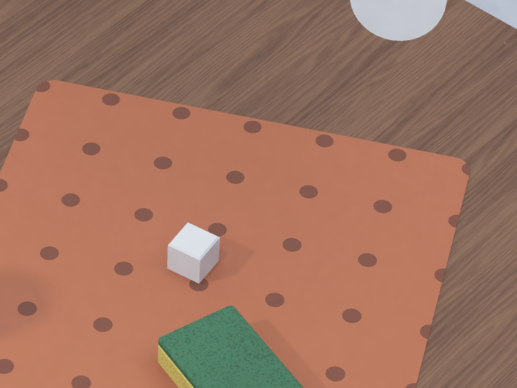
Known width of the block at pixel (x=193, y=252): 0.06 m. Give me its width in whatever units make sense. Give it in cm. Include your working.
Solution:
True size = 6.0 cm, as given
So the width is 6.0 cm.
